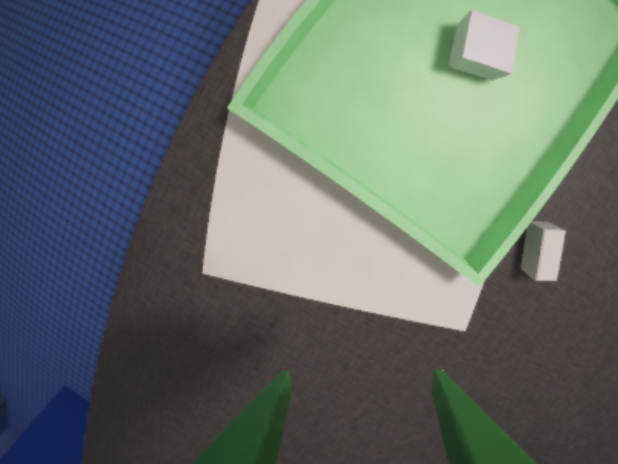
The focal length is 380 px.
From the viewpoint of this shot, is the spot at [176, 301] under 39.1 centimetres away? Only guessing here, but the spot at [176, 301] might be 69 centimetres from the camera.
yep

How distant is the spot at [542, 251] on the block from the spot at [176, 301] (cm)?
about 31.7 centimetres

